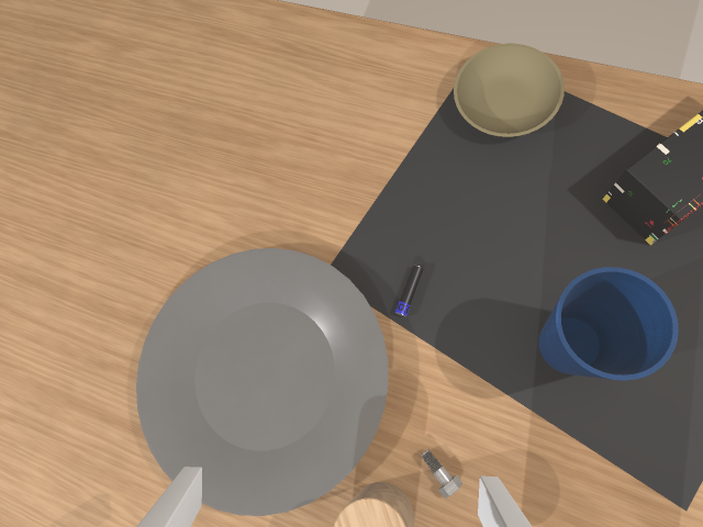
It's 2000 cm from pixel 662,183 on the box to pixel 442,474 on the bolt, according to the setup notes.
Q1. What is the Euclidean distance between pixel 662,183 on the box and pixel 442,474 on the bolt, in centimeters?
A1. It looks closer to 27.3 cm, so I'd double-check that 2000 cm.

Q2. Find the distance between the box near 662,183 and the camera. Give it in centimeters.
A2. About 37.9 cm.

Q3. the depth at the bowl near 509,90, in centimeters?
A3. About 48 cm.

